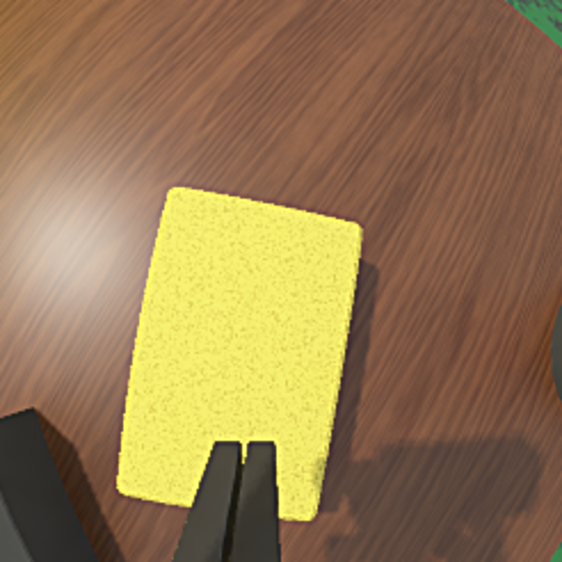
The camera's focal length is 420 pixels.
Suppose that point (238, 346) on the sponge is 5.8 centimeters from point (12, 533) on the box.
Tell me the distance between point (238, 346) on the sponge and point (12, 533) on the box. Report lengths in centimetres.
5.8 centimeters.
